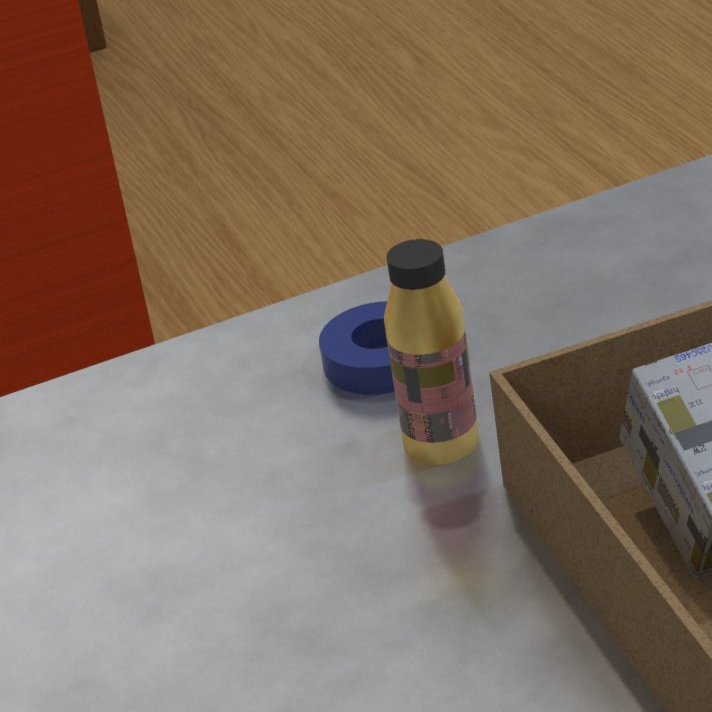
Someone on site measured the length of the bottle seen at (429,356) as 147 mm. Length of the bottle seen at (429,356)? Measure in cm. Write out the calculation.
Physical size = 14.7 cm (your figure)
So the length is 14.7 cm.
